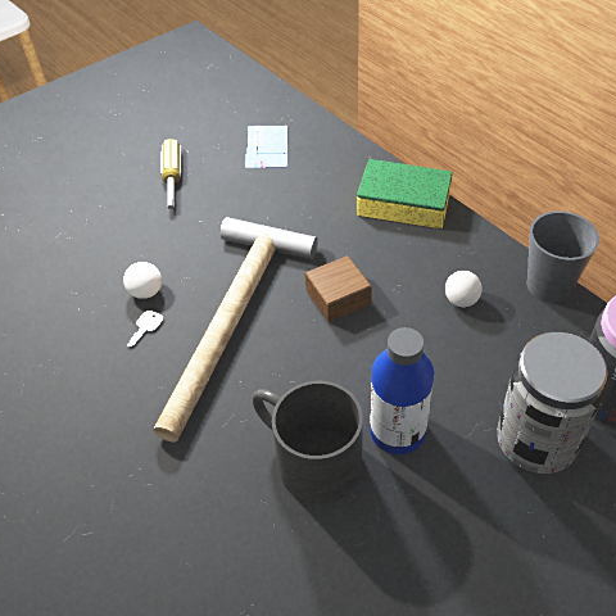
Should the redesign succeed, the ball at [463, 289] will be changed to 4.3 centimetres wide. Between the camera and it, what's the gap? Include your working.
Physical size ~ 3.8 cm
Edges: (445, 288), (481, 288)
Size in the image = 481 - 445 = 36 px
Focal length ~ 770 px
Depth = focal length * physical size / size in the image = 770 * 3.8 / 36 = 81.3 cm
